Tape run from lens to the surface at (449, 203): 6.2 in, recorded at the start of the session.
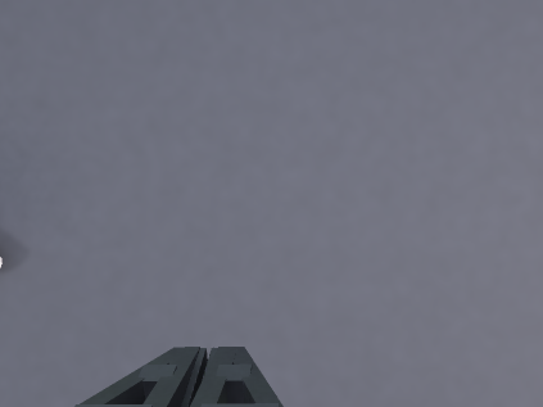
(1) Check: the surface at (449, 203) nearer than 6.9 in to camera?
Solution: Yes.
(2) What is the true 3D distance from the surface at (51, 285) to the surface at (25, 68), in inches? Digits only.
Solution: 2.8
